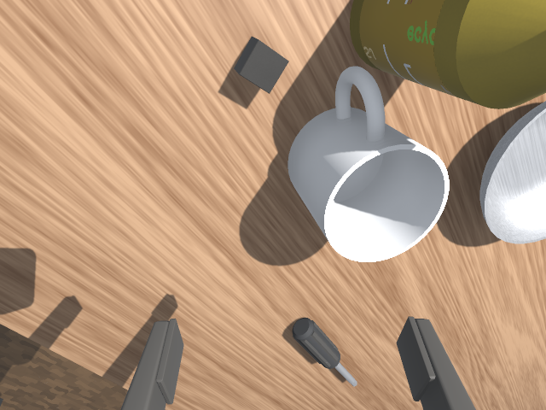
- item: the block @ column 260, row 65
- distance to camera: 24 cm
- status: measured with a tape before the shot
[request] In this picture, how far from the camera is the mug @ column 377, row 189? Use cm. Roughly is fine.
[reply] around 33 cm
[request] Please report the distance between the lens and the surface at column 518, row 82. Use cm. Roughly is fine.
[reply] around 16 cm
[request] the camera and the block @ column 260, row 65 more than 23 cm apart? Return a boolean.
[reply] true
